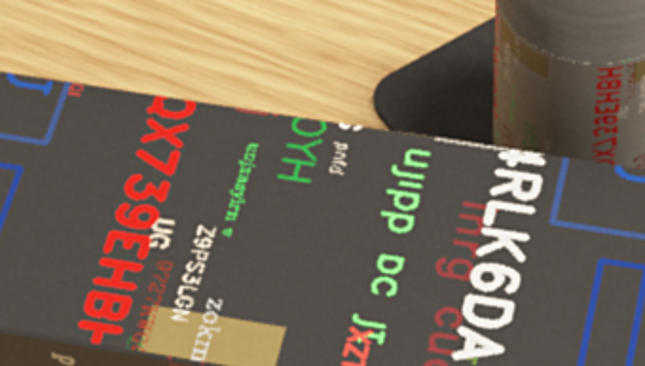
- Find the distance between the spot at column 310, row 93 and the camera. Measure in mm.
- 648 mm
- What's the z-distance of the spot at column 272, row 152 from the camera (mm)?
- 548 mm
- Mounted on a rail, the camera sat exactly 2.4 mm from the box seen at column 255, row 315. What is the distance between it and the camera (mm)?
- About 522 mm, going by the photo. Is 2.4 mm a typo?
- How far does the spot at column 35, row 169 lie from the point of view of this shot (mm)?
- 548 mm
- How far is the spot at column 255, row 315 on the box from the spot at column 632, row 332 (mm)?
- 81 mm
